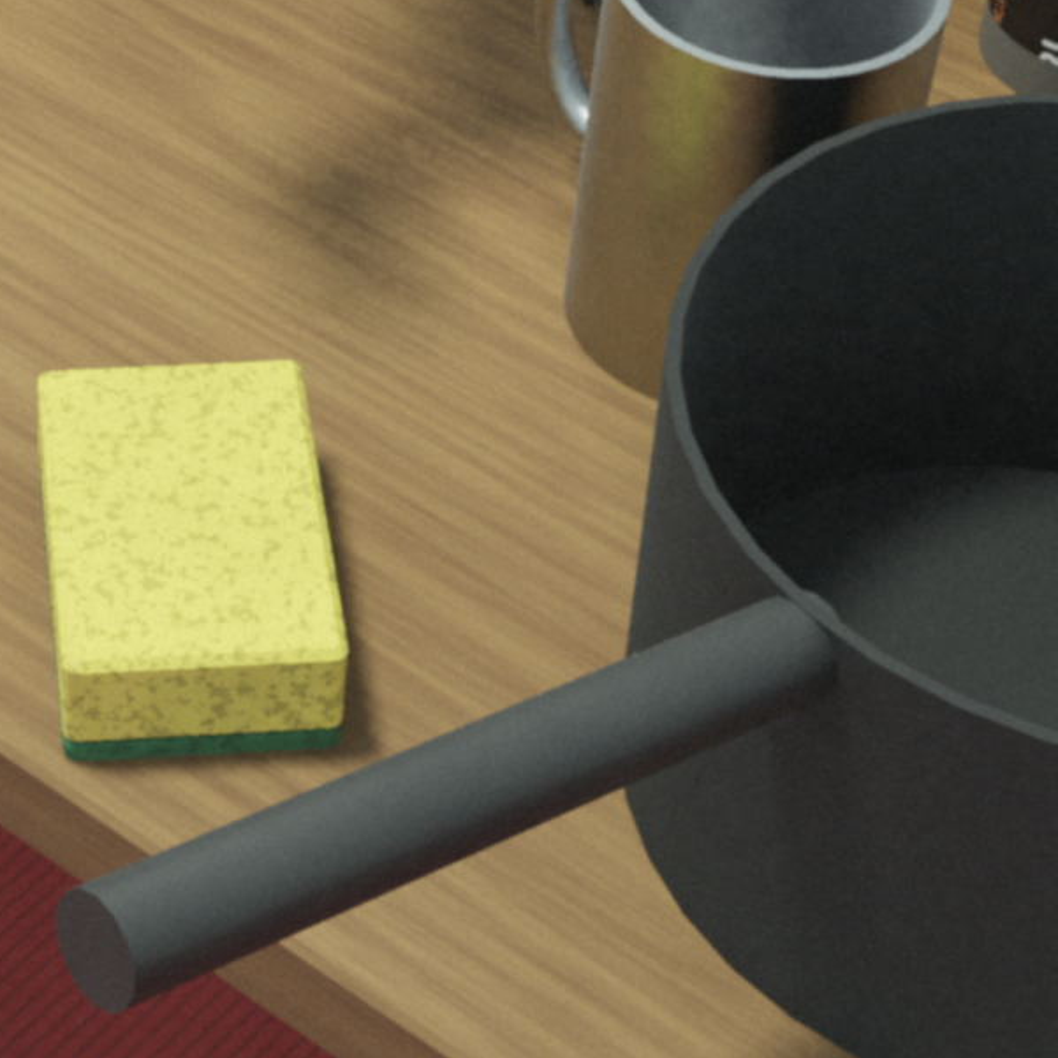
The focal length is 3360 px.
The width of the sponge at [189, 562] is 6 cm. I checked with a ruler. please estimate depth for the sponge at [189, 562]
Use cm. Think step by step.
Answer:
Real span ≈ 6.0 cm (your figure)
Opposite edges: (48, 571), (330, 548)
Span in the image = √((330 − 48)² + (571 − 548)²) = 283 px
Distance = focal length × real span / span in the image = 3360 × 6.0 / 283 = 71.2 cm
